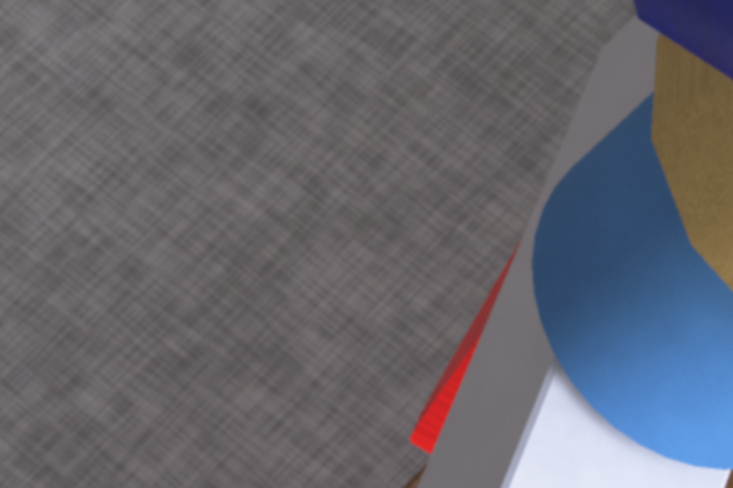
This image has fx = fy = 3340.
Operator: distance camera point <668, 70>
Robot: 44.6 centimetres
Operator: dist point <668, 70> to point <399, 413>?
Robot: 147.1 centimetres
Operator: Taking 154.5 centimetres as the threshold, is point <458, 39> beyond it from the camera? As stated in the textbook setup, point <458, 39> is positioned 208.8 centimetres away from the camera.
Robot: yes
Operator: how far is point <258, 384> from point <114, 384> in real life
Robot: 8.5 centimetres
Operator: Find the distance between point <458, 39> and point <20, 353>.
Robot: 33.9 centimetres
